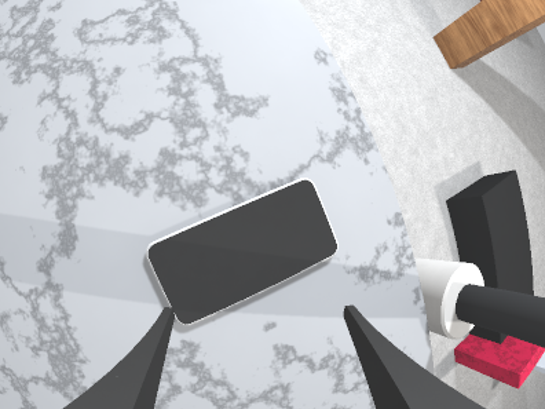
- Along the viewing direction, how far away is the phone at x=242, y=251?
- Roughly 22 centimeters.
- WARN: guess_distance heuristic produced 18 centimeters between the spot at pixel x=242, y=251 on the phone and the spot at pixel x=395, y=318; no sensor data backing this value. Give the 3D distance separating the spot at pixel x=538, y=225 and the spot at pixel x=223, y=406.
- About 232.2 centimeters apart.
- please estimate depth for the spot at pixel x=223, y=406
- About 21 centimeters from the camera.
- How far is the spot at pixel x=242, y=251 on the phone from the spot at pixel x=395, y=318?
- Straight line: 17.6 centimeters.
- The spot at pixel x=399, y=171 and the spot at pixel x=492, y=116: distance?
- They're about 96.6 centimeters apart.
